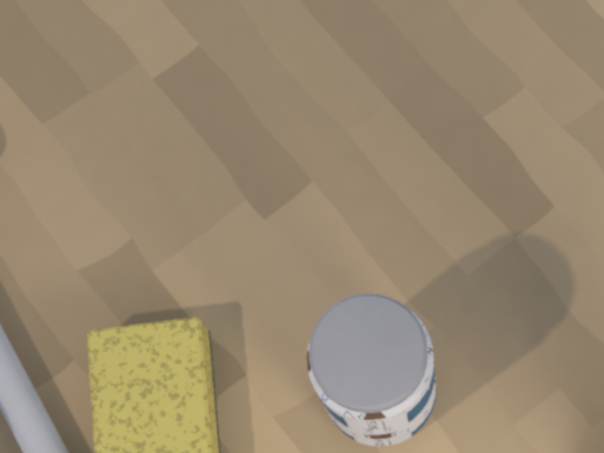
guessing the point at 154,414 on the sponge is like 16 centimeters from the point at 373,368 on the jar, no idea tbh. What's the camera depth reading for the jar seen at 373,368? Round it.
The distance from the camera to the jar seen at 373,368 is 79 centimeters.
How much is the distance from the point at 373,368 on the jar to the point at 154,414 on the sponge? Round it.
Taking depth into account, the point at 373,368 on the jar and the point at 154,414 on the sponge are 17 centimeters apart.
